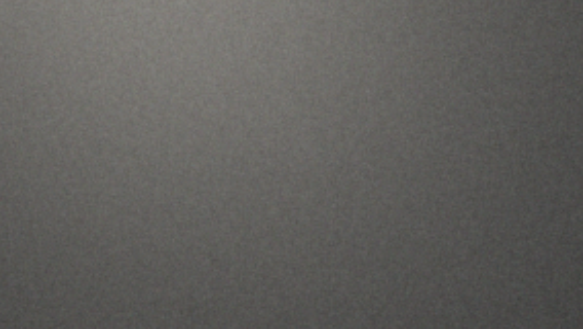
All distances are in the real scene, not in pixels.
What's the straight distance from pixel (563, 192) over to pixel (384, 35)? around 3.6 cm
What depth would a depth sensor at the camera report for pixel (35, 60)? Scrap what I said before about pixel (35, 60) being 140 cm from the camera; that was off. around 12.3 cm
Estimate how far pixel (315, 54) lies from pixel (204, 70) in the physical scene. around 1.7 cm
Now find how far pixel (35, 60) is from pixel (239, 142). around 3.4 cm
